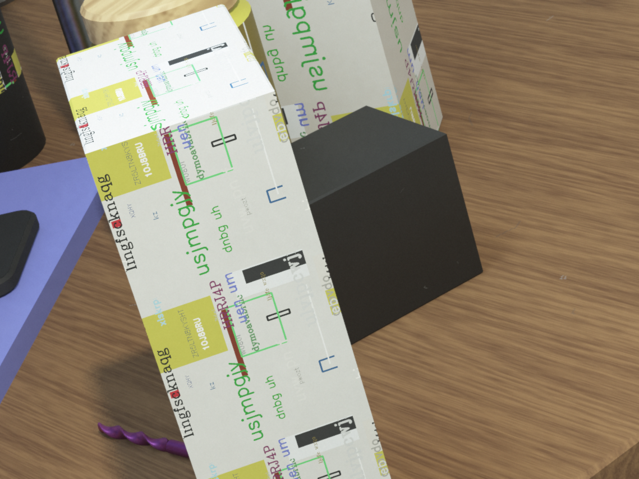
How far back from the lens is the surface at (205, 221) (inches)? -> 24.9 inches.
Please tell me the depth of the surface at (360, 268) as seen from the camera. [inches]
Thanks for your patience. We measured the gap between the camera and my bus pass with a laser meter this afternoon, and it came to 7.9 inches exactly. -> 33 inches.
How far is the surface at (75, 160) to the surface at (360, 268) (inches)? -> 10.6 inches.
